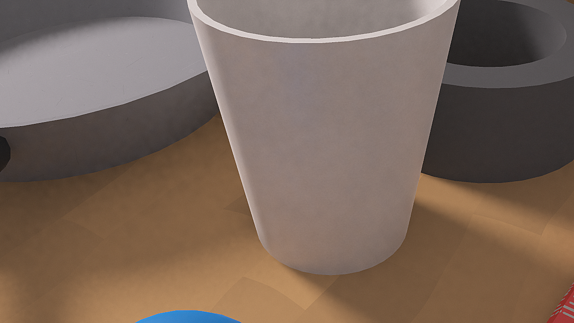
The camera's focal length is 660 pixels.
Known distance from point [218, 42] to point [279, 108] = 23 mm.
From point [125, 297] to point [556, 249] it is 142 mm.
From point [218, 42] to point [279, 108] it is 23 mm.
